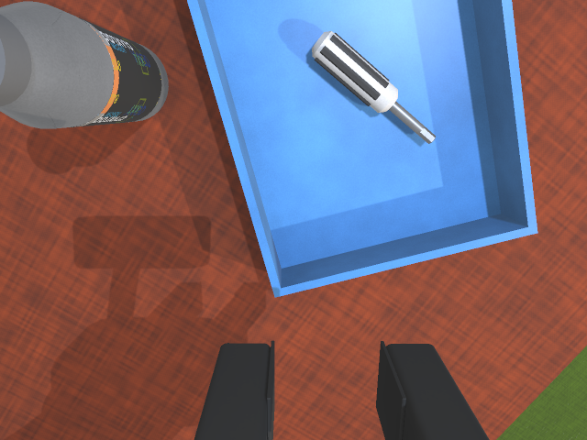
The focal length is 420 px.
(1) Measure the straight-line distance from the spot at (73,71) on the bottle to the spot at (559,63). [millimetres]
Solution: 270 mm.
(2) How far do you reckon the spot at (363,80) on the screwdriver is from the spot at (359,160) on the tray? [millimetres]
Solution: 52 mm.
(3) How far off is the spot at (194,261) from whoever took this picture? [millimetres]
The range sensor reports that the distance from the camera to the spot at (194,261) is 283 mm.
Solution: 283 mm.
